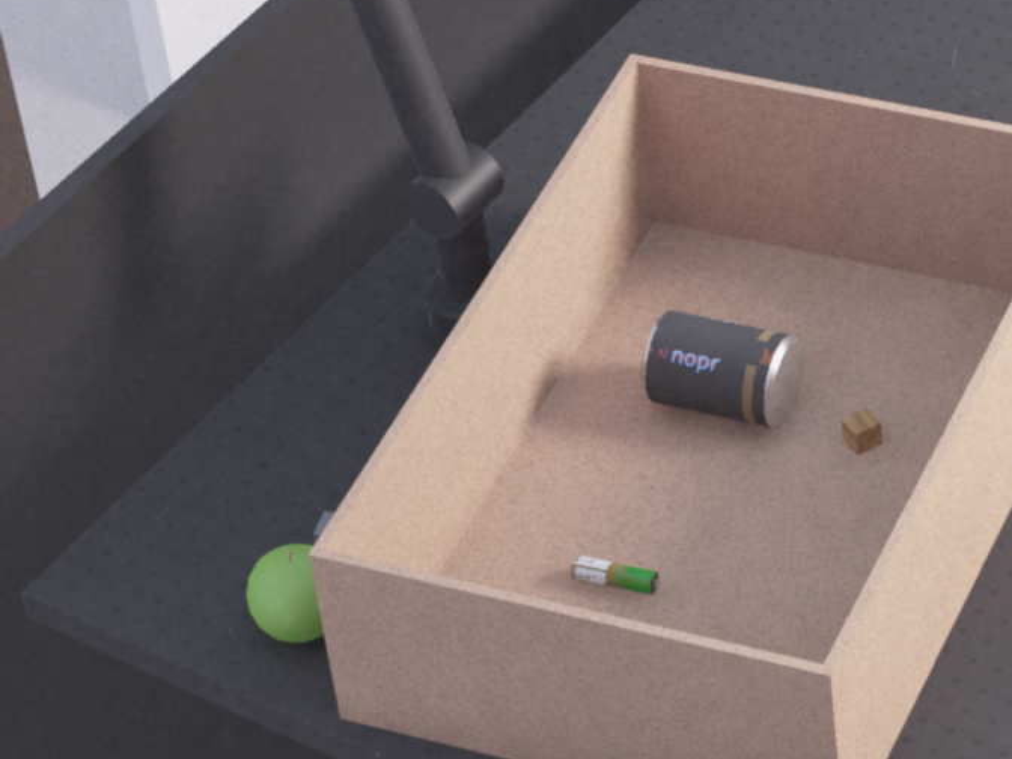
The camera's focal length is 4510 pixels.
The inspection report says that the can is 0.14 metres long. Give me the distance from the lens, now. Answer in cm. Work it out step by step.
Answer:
Actual size = 14.0 cm (given)
Endpoints: (643, 351), (799, 385)
Apparent size = √((799 - 643)² + (385 - 351)²) = 160 px
Depth = focal length · actual size / apparent size = 4510 · 14.0 / 160 = 394.6 cm
